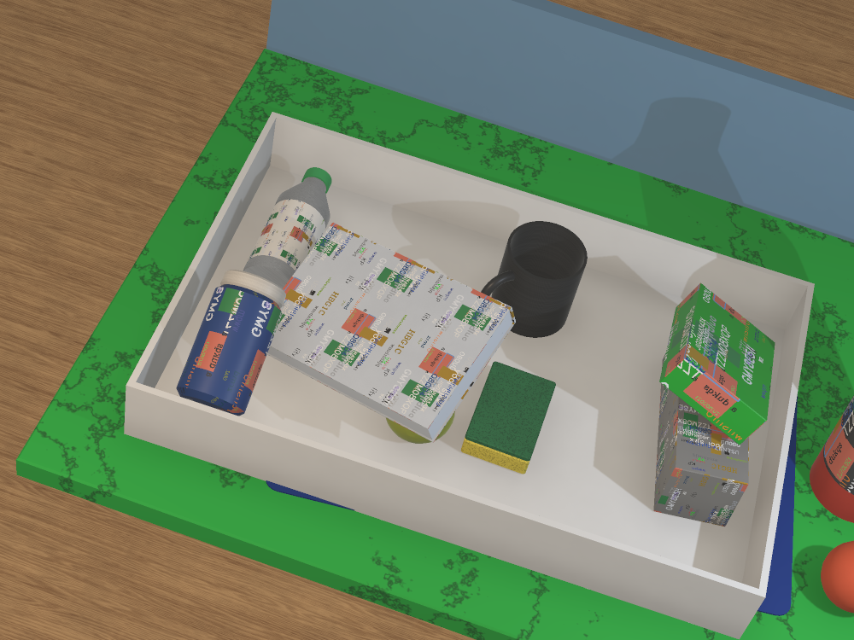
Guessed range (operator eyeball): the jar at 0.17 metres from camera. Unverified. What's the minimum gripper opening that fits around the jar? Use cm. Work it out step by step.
Distance: about 149.2 cm
Endpoints: (199, 328), (266, 354)
Span in the image = sqrt((266 - 199)^2 + (354 - 328)^2) = 72 px
Focal length: about 1610 px
Actual span = distance * span in the image / focal length = 149.2 * 72 / 1610 = 6.7 cm
